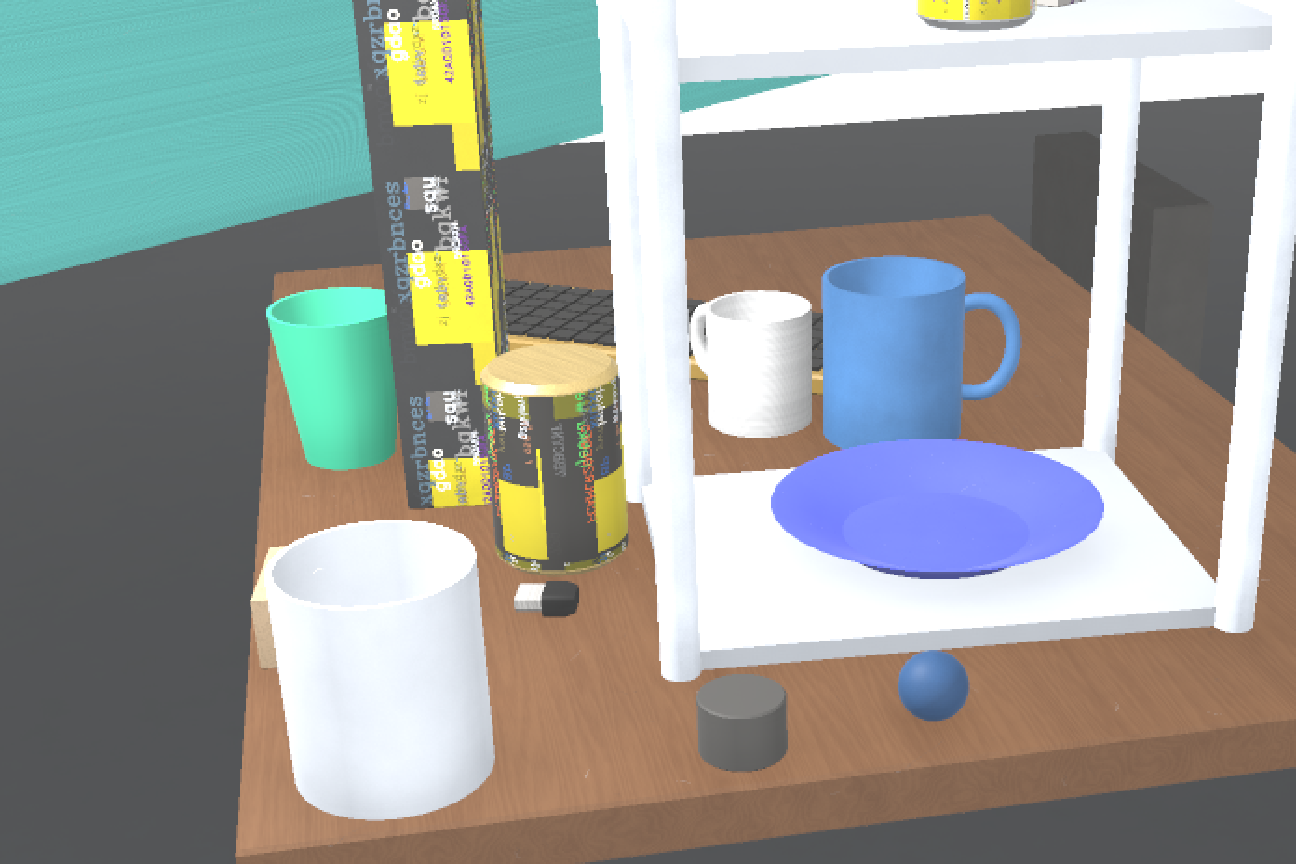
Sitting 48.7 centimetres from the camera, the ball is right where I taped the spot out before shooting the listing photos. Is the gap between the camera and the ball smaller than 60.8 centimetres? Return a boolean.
True
